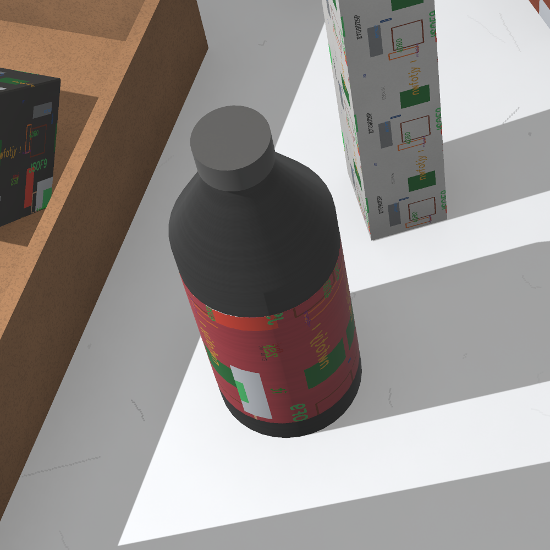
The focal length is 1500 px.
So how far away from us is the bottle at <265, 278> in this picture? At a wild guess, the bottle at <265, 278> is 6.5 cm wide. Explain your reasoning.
Physical size ≈ 6.5 cm
Endpoints: (184, 285), (343, 256)
Size in the image = √((343 - 184)² + (285 - 256)²) = 162 px
Distance from the camera = focal length × physical size / size in the image = 1500 × 6.5 / 162 = 60.2 cm
